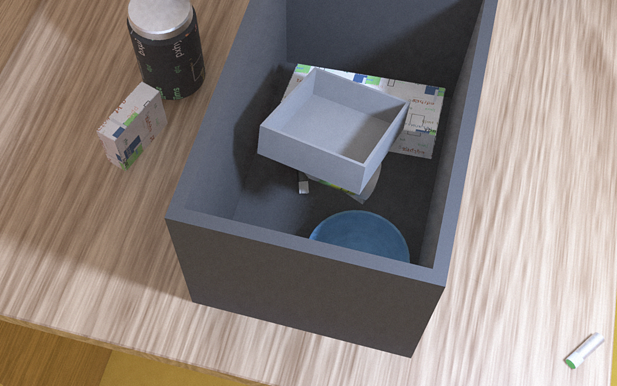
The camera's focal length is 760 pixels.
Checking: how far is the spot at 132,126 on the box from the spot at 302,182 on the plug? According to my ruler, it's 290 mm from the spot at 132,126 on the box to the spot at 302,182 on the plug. 290 mm
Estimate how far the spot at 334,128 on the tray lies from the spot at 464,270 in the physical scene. Straight line: 312 mm.
